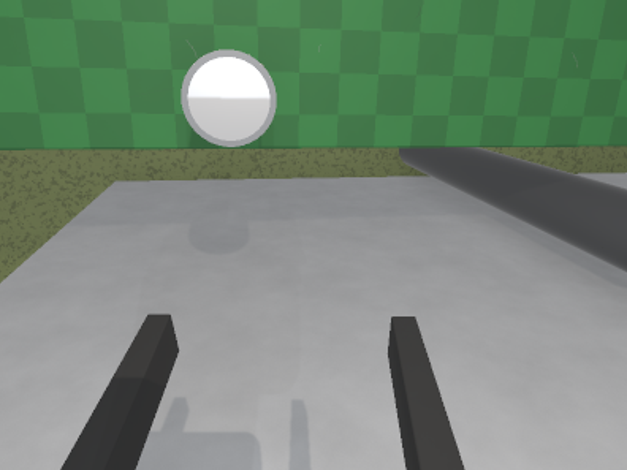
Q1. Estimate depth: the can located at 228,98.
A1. 24.1 cm.

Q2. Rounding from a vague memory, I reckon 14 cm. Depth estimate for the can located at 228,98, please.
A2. 24.1 cm.

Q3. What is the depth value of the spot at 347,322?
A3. 45.1 cm.

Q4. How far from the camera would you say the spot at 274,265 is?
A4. 58.1 cm.

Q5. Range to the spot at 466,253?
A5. 63.4 cm.

